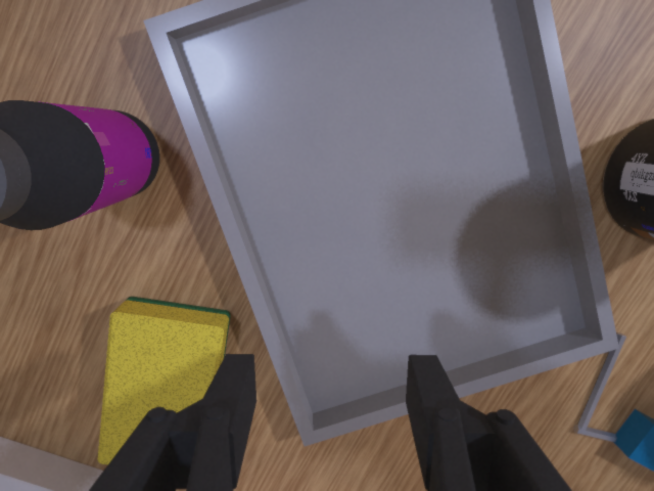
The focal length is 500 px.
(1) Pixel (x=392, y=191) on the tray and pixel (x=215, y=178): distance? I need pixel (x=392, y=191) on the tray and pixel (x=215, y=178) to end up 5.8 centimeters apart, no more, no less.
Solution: approx. 9.3 centimeters
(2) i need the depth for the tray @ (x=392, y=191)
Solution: approx. 26.8 centimeters
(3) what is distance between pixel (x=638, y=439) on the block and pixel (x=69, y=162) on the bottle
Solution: approx. 32.8 centimeters
